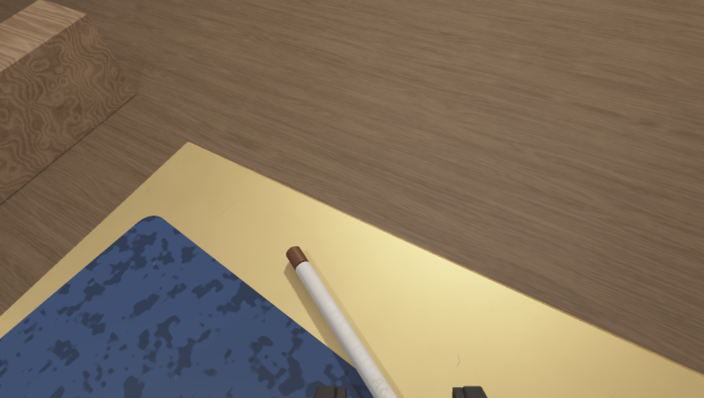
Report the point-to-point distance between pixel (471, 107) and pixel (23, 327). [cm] 111 cm
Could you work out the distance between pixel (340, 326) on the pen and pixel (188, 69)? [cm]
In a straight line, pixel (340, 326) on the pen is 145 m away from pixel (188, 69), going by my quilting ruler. 145 m can't be right. It looks like about 145 cm.
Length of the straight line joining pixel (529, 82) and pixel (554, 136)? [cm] 20 cm
